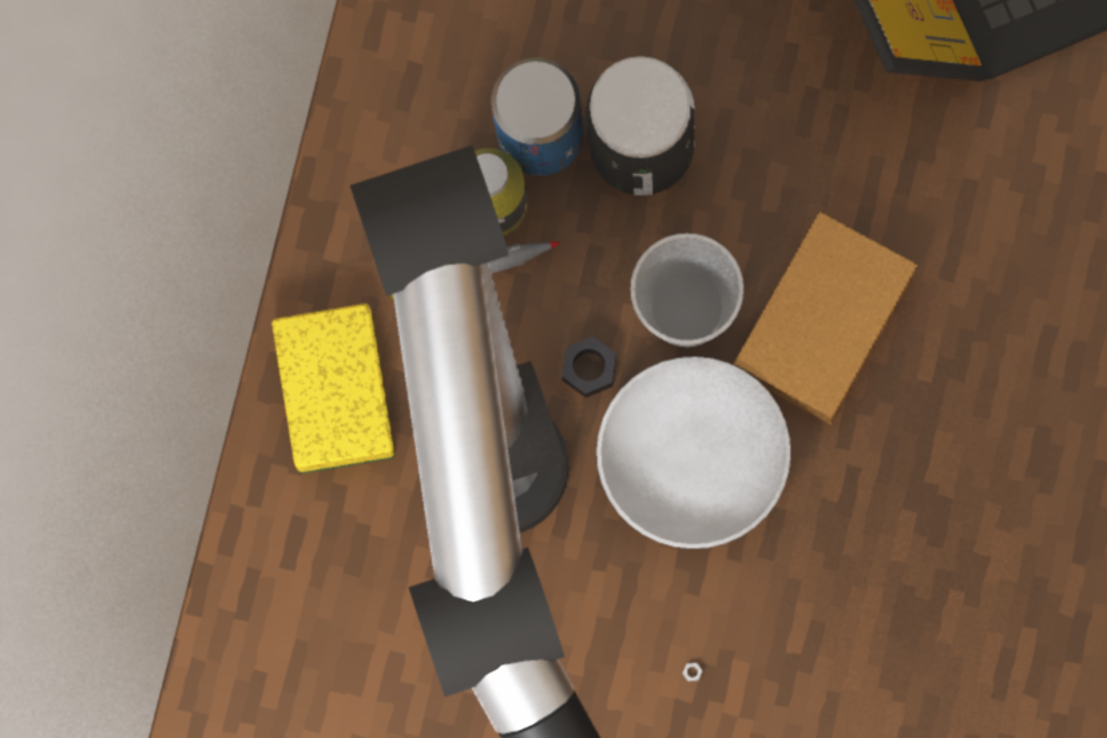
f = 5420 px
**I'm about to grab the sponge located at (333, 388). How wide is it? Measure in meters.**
0.07 m

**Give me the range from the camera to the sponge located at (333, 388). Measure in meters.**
4.07 m

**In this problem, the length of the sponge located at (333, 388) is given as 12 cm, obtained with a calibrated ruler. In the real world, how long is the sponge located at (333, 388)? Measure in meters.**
0.12 m

